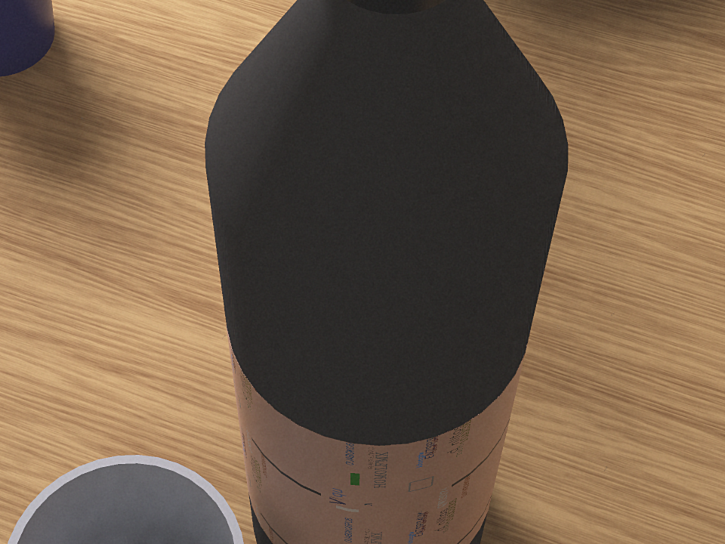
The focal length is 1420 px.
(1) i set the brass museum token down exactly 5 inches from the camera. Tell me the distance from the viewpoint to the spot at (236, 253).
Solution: Roughly 13 inches from the viewpoint.
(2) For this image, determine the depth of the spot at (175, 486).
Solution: 19 inches.
